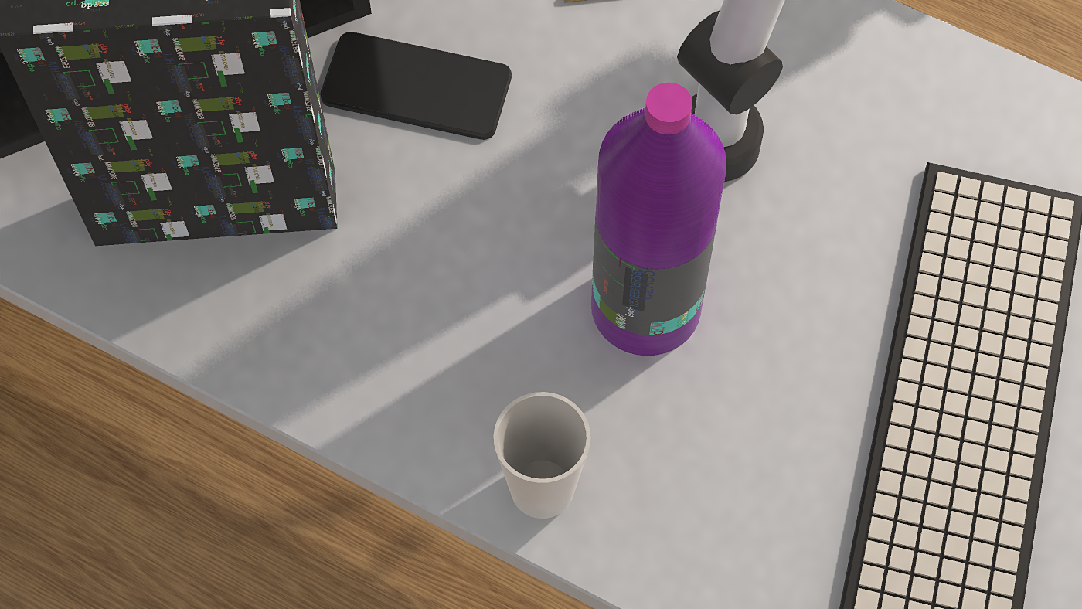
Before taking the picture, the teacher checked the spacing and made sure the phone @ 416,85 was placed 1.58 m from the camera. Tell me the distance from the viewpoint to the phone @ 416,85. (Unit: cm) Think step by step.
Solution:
Distance from the camera = 158.0 cm (as stated)
Answer: 158.0 cm
